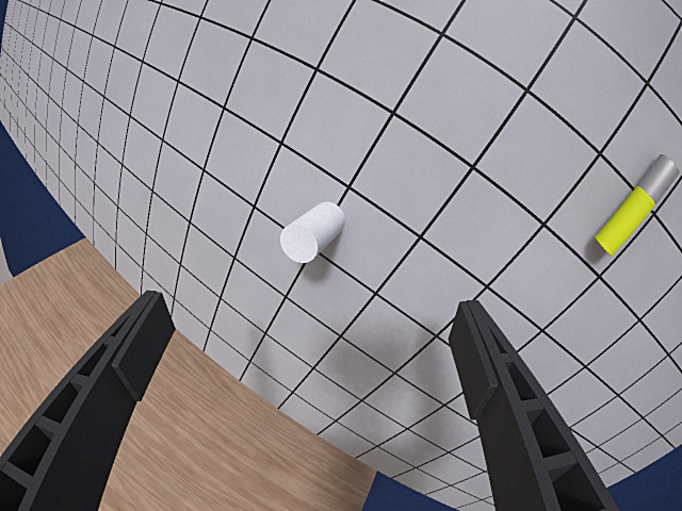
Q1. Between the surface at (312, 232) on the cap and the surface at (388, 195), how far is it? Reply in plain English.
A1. Approximately 3.6 centimeters.

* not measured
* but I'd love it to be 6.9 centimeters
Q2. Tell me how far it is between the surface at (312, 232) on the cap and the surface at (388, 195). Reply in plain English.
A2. Around 3.6 centimeters.

